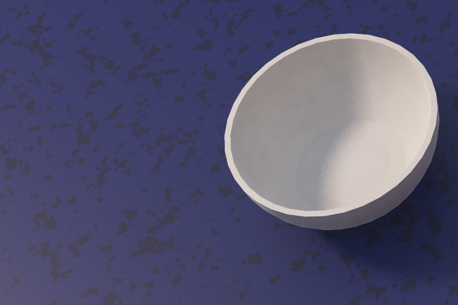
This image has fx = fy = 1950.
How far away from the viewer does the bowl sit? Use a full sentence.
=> The z-distance from the camera to the bowl is 0.969 m.
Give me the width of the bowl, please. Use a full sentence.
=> The span of the bowl from edge to edge is 0.105 m.
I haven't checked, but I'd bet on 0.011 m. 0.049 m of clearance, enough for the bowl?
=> Nope
